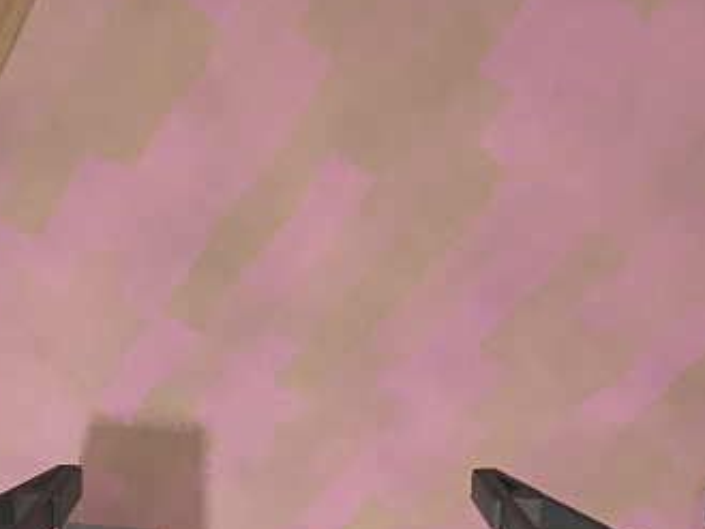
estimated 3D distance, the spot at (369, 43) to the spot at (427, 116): 28 millimeters
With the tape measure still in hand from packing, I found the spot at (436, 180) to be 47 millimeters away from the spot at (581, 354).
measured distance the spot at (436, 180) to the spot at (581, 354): 47 millimeters
